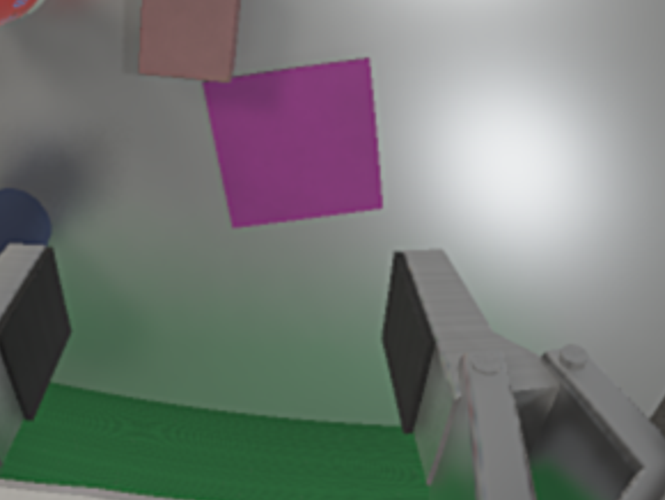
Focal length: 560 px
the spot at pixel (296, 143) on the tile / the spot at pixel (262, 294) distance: 13 cm
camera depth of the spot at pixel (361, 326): 46.5 cm
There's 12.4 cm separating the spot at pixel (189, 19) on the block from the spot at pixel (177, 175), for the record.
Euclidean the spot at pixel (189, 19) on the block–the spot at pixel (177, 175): 12.4 cm
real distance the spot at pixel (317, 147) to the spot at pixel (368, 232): 7.9 cm
